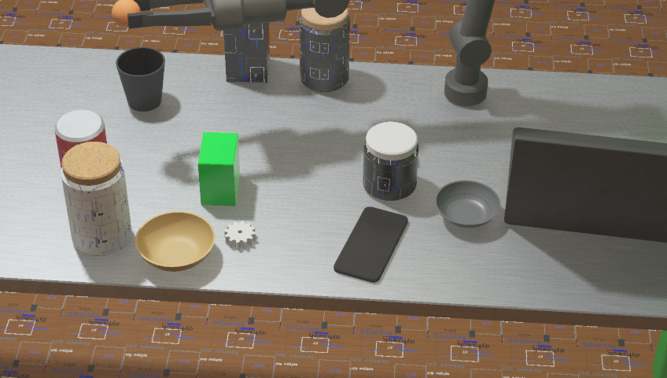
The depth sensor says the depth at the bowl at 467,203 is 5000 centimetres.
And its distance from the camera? About 206 centimetres, going by the photo. Is 5000 centimetres a typo?
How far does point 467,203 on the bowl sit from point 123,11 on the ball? I get 59 centimetres.
